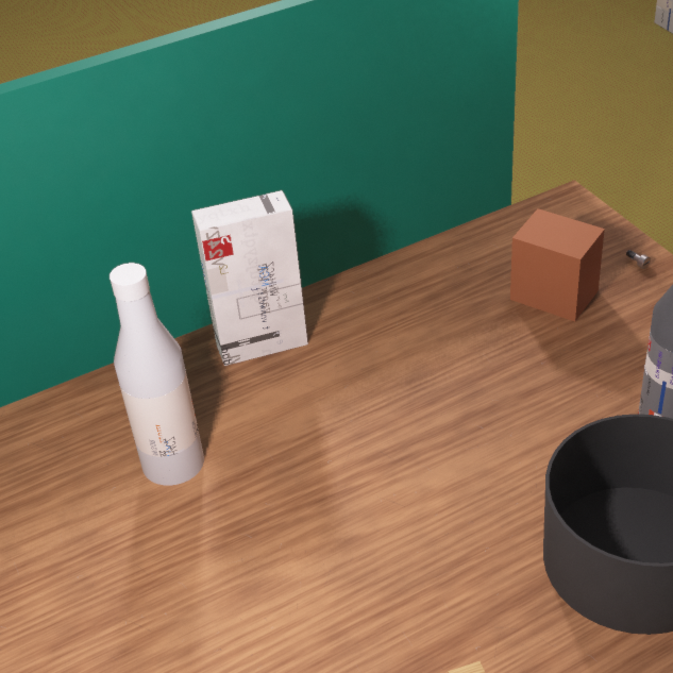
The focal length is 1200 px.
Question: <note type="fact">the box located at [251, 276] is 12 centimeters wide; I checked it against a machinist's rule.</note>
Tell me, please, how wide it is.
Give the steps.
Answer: True span = 12.0 cm (given)
Answer: 12.0 cm
